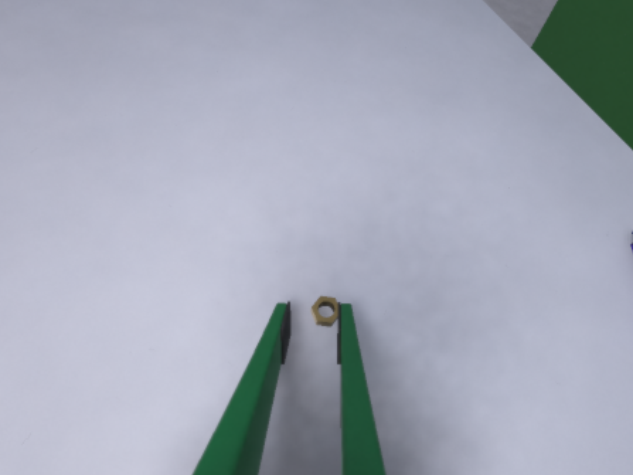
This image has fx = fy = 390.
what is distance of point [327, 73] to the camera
297 mm.
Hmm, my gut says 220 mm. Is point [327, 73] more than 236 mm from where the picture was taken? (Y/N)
Y.
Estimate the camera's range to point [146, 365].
183 mm.
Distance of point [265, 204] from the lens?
230 mm.
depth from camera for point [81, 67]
280 mm.
